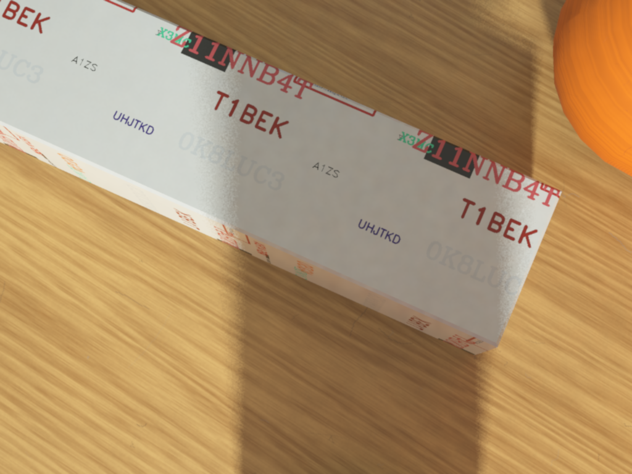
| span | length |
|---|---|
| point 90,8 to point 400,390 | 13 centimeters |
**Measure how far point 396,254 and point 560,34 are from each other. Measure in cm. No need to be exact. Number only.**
7

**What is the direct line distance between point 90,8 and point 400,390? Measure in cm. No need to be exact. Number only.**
13

